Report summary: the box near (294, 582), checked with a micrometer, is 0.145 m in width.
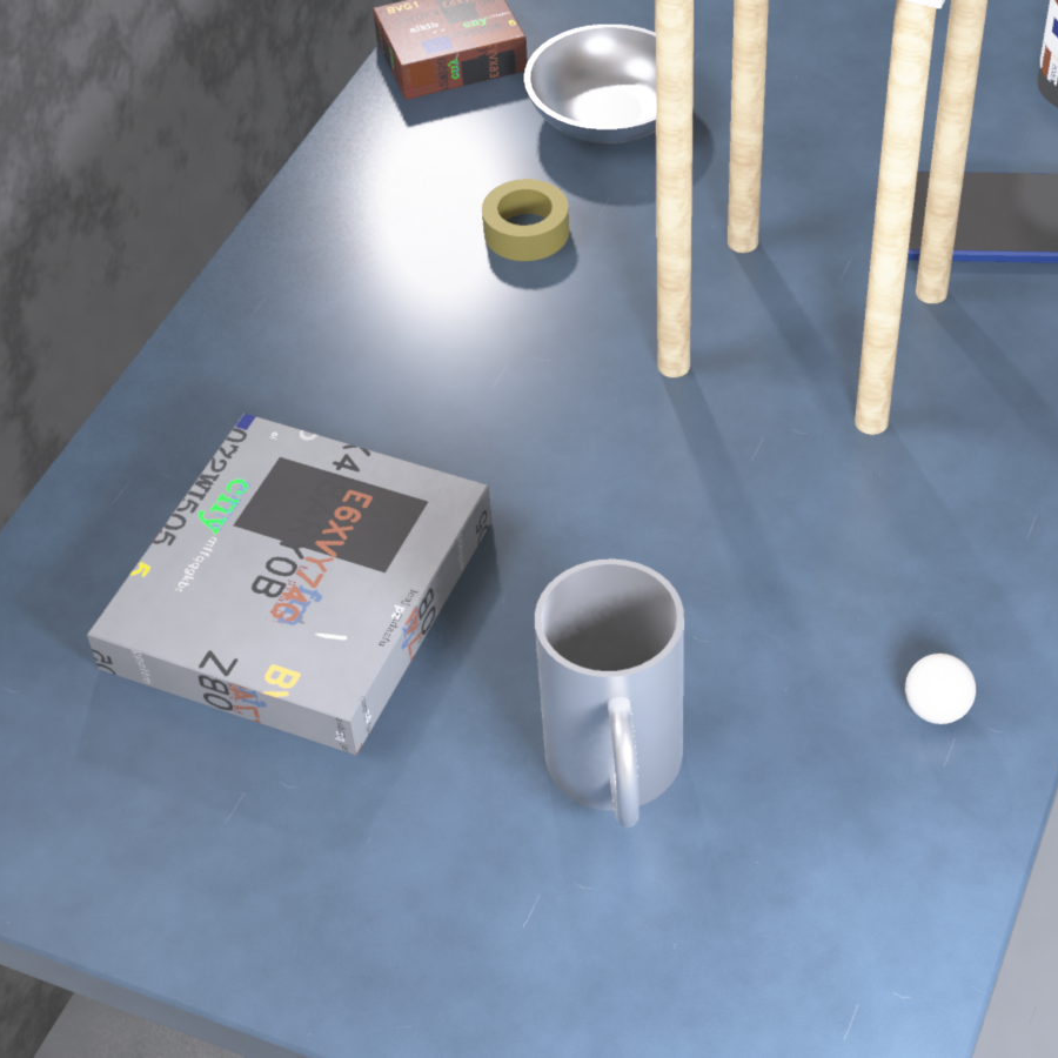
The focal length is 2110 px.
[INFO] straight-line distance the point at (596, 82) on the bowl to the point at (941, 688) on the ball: 0.517 m
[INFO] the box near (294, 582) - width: 0.145 m
